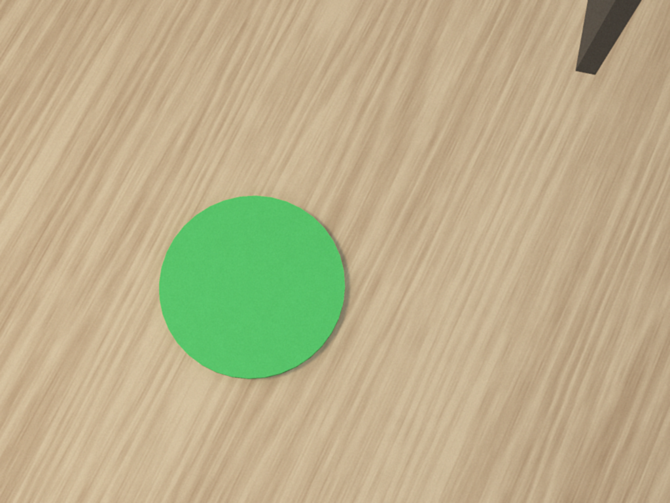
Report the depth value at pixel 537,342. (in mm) 445 mm
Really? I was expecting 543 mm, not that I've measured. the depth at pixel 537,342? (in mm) 445 mm
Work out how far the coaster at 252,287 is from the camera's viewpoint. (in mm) 448 mm
